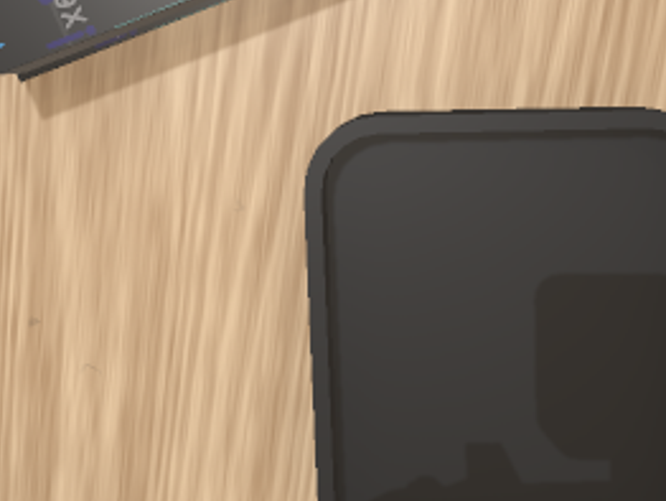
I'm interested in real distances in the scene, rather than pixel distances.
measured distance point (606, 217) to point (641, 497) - 6.9 centimeters
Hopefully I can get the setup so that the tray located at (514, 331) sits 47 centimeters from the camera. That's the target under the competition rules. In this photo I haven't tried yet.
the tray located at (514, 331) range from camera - 20.2 centimeters
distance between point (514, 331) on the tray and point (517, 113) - 5.2 centimeters
